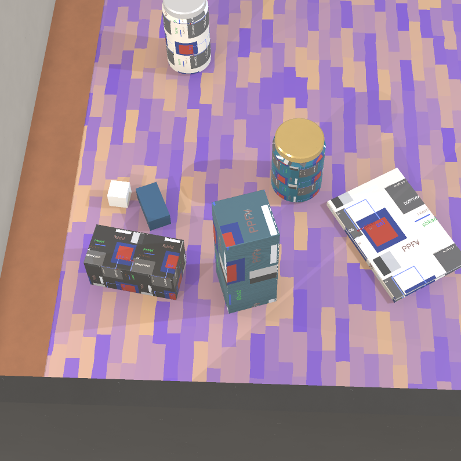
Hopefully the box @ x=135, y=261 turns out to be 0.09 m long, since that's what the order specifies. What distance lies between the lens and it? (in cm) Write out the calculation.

Physical span ~ 13.9 cm
Opposite edges: (87, 252), (183, 270)
Span in the image = sqrt((183 - 87)**2 + (270 - 252)**2) = 98 px
Focal length ~ 940 px
Distance from the camera = focal length * physical span / span in the image = 940 * 13.9 / 98 = 133.3 cm
